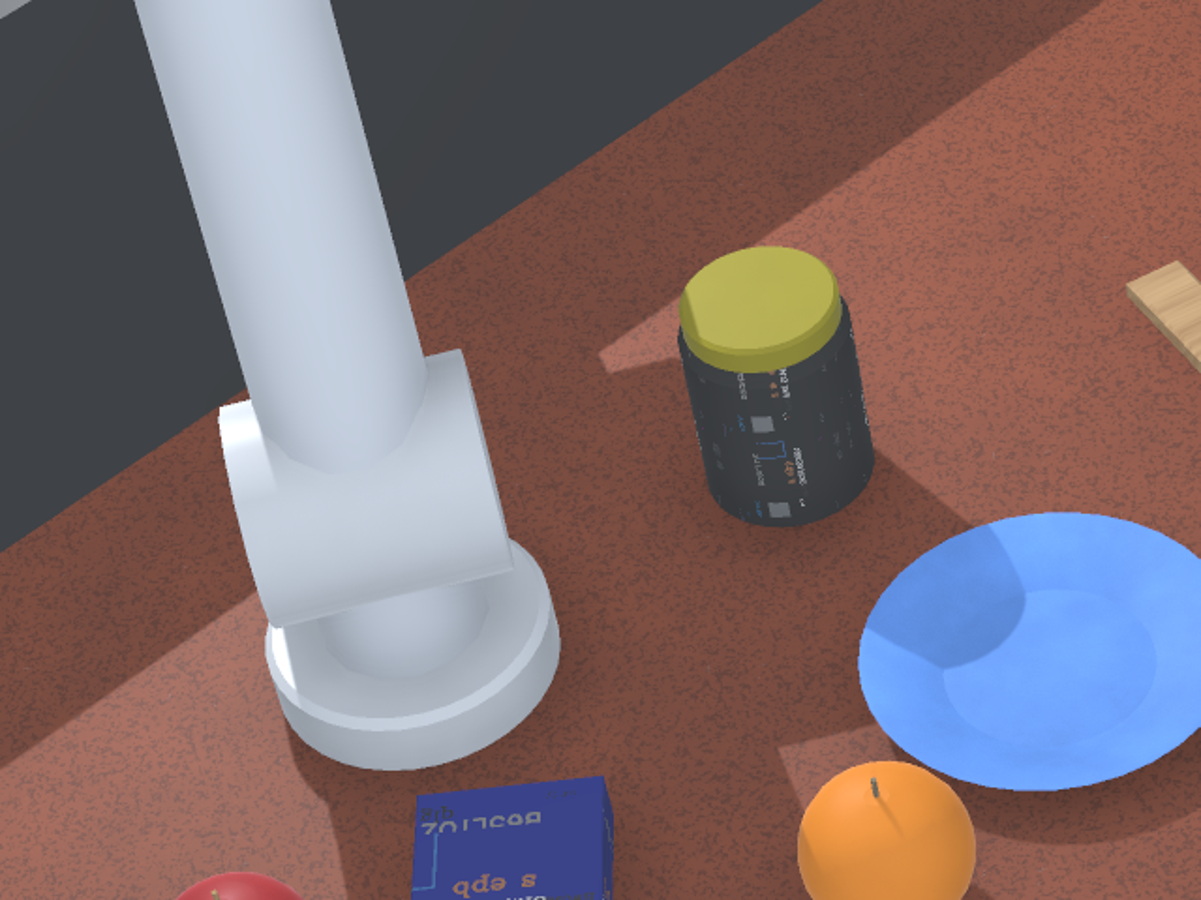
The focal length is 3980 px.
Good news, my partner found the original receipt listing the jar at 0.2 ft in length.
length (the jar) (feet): 0.2
